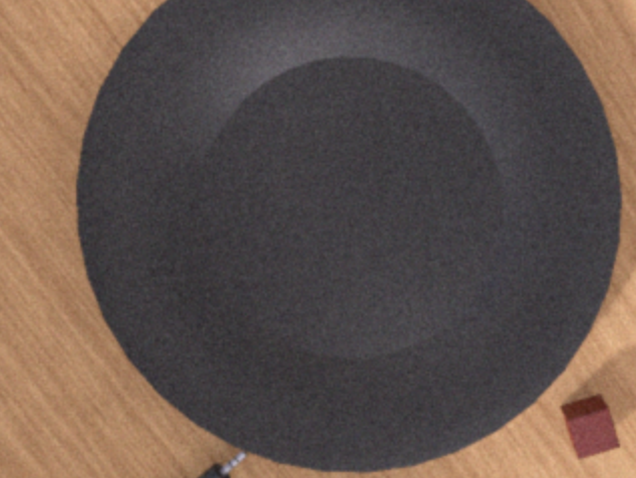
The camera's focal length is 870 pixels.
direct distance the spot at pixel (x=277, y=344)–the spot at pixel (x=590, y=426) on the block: 14 centimeters
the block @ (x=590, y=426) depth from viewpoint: 35 centimeters
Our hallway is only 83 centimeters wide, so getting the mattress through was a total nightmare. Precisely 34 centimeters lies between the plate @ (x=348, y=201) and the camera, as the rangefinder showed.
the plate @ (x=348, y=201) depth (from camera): 34 centimeters
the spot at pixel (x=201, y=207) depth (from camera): 35 centimeters
